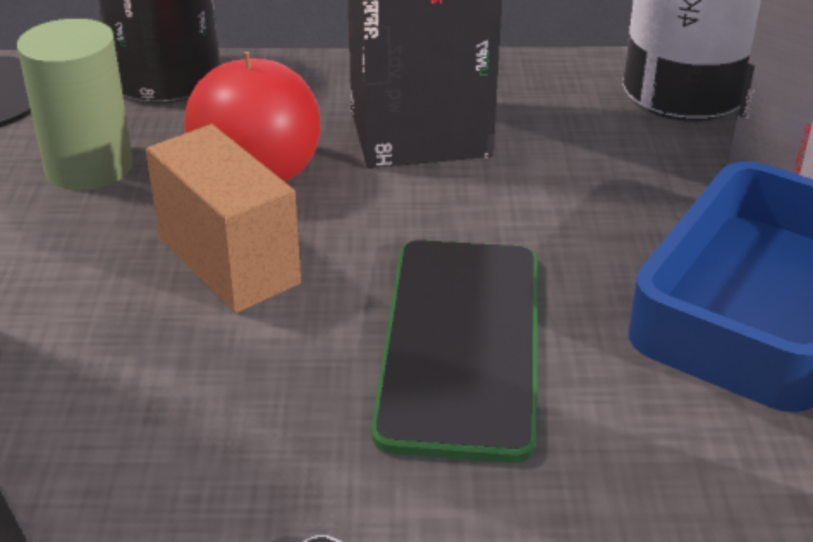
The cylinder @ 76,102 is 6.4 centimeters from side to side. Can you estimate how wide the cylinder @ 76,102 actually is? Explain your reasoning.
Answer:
True size = 6.4 cm (your figure)
No estimate is needed, so the answer is 6.4 cm.
